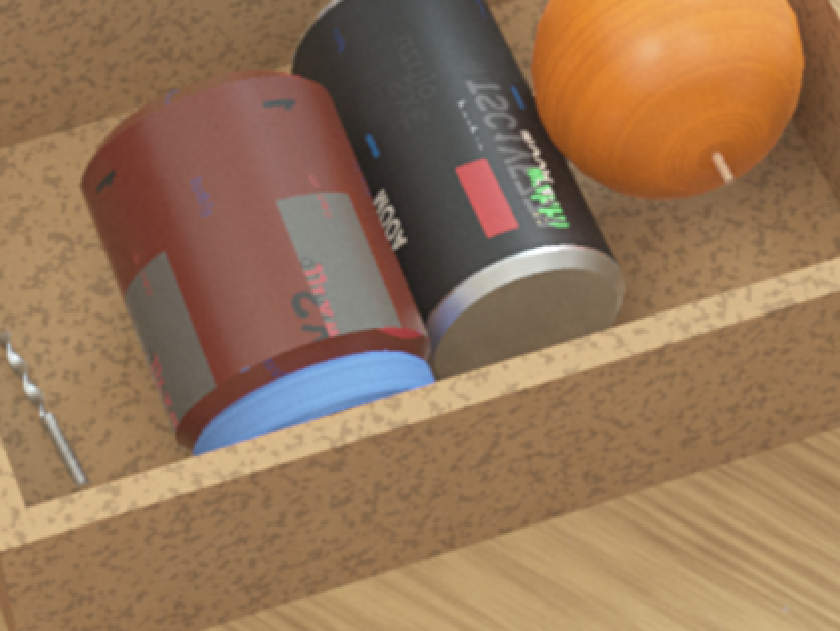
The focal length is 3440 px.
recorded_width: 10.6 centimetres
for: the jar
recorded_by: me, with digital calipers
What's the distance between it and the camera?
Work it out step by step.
Physical size = 10.6 cm (from the question)
Opposite edges: (126, 303), (374, 209)
Size in pixels = sqrt((374 - 126)**2 + (303 - 209)**2) = 265 px
Distance = focal length * physical size / size in pixels = 3440 * 10.6 / 265 = 137.6 cm
